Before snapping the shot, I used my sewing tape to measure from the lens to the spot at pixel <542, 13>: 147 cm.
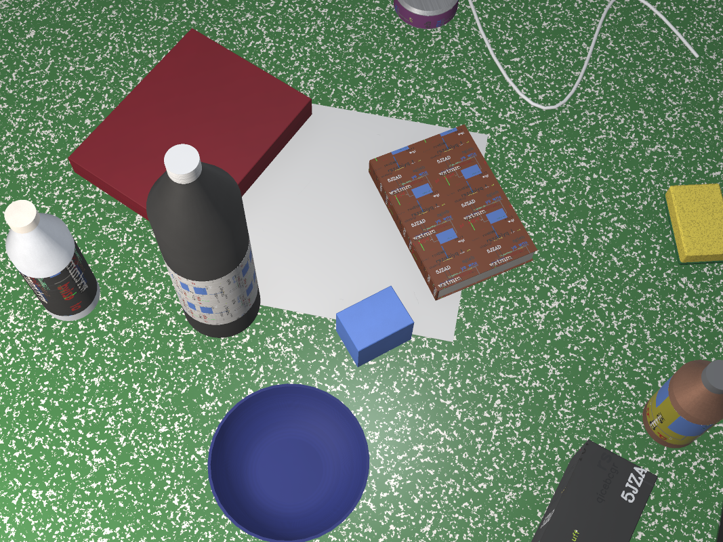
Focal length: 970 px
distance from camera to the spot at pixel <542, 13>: 147 cm.
